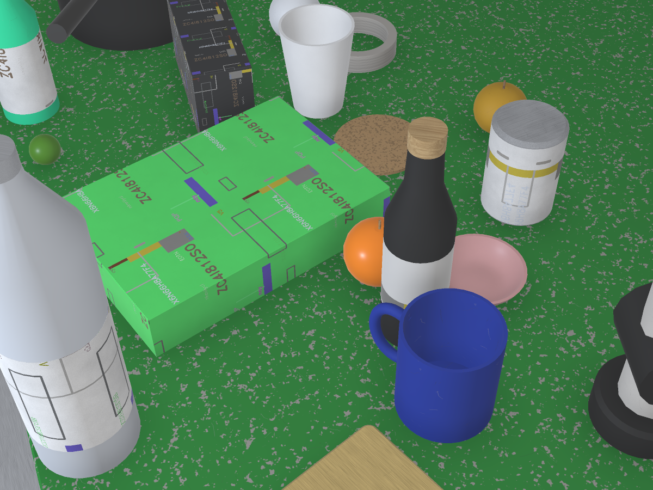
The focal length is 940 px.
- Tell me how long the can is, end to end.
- 12.6 cm
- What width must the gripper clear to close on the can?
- 7.2 cm
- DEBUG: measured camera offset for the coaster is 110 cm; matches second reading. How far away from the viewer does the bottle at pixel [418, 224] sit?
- 78.3 cm
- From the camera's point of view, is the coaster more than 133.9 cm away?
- no
